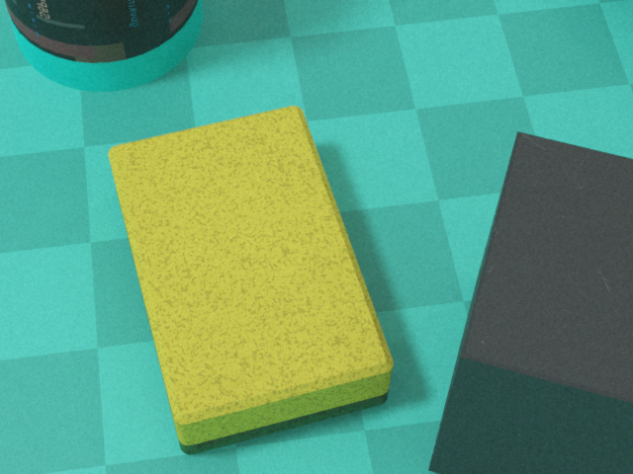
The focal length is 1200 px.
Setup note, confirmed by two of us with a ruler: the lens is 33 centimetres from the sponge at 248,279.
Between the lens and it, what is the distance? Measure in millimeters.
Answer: 330 mm
